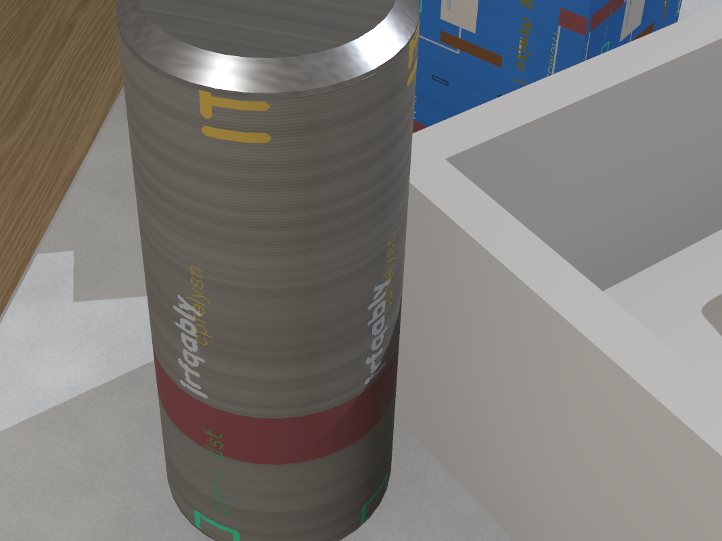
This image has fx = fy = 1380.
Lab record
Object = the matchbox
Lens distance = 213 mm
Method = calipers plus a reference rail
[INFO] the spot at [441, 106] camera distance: 413 mm
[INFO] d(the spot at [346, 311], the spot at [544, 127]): 80 mm
